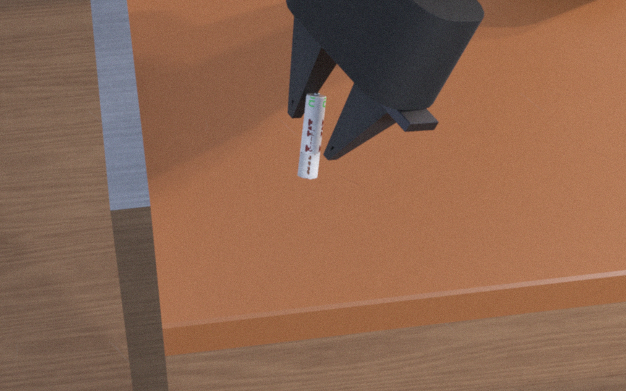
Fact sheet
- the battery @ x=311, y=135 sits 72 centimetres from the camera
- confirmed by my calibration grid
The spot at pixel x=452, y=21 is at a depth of 65.2 centimetres.
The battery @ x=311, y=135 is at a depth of 72 centimetres.
